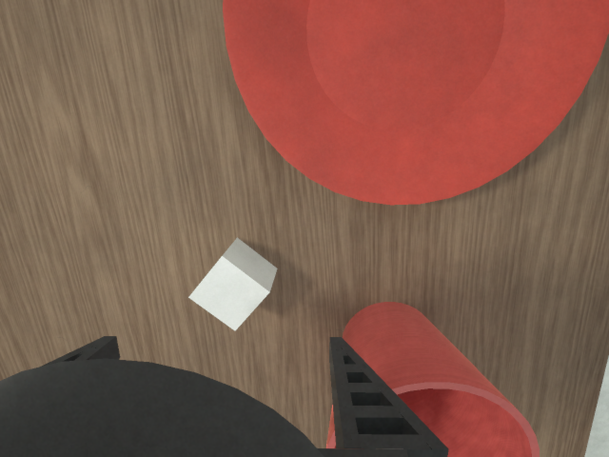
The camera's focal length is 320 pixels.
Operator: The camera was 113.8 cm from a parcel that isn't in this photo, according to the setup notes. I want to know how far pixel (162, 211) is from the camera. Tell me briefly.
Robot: Around 19 cm.
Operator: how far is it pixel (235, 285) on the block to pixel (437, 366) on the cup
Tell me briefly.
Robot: 10.1 cm
